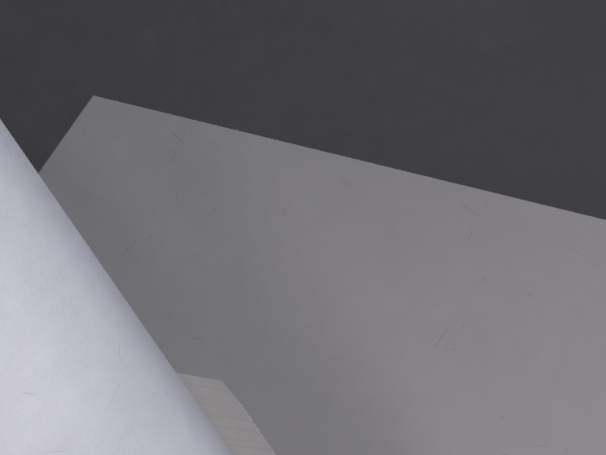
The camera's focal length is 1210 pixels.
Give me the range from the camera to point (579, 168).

1521 millimeters.

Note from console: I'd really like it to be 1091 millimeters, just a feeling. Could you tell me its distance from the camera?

1521 millimeters.

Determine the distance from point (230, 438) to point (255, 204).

317 millimeters.

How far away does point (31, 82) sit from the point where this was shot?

1718 millimeters.

